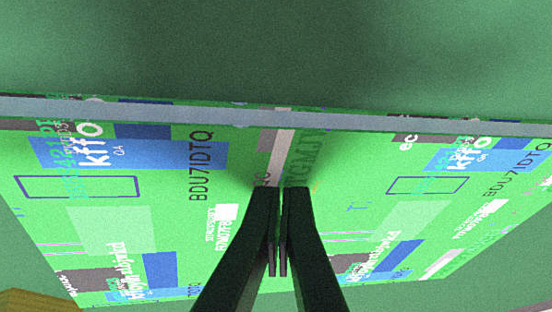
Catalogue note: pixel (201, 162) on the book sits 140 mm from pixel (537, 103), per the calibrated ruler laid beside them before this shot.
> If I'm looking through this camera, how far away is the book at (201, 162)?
approx. 143 mm
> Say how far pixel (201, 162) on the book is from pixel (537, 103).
140 mm
